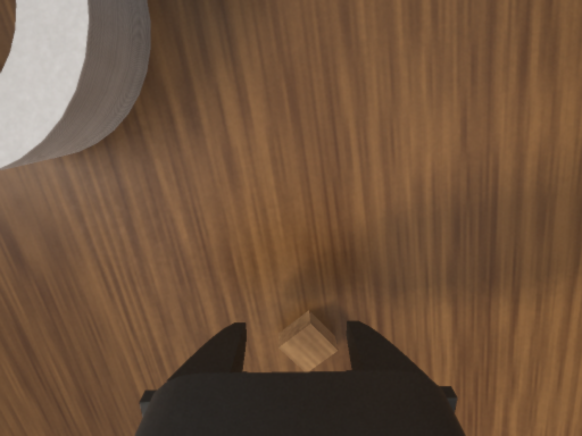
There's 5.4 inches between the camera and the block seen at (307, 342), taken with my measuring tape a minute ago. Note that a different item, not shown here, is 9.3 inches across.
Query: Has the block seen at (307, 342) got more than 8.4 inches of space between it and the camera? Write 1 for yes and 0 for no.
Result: 0
